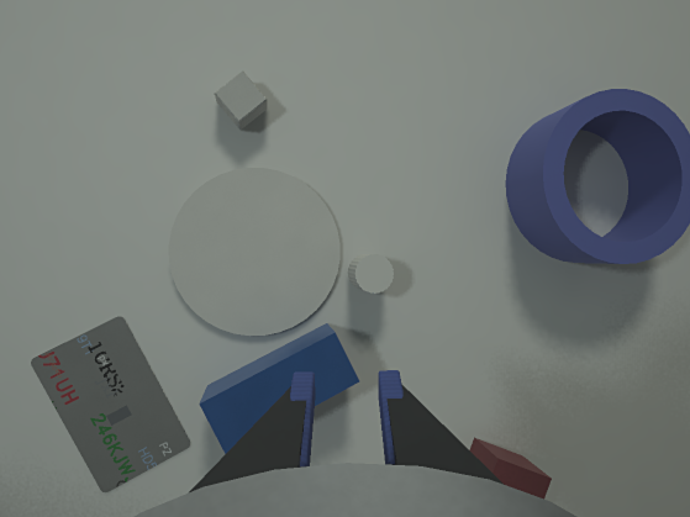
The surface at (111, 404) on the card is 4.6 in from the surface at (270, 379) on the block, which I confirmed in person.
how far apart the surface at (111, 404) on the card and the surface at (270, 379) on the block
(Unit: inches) 4.6 in.
